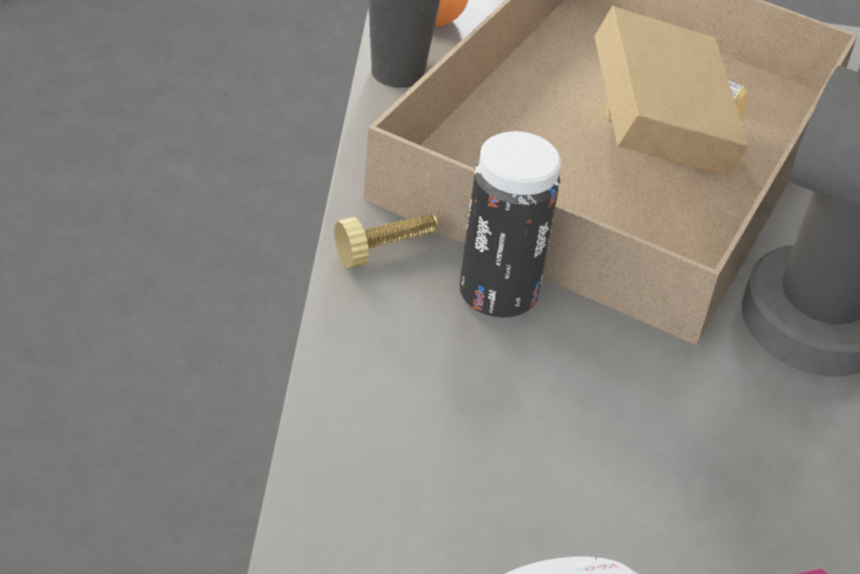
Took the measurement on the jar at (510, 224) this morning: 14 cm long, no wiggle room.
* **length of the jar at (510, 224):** 14 cm
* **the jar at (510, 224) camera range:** 92.8 cm
